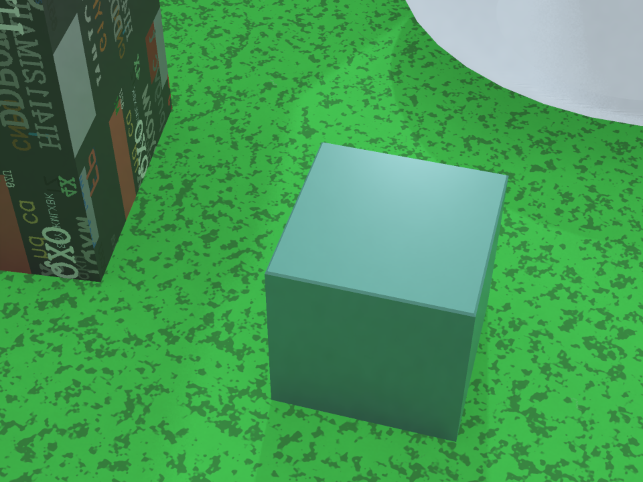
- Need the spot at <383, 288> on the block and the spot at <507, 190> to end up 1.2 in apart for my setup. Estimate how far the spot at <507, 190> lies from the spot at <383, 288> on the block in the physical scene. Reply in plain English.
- The vector from the spot at <383, 288> on the block to the spot at <507, 190> has a length of 4.6 in.
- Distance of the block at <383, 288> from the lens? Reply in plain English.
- The range from the camera to the block at <383, 288> is 10.2 in.
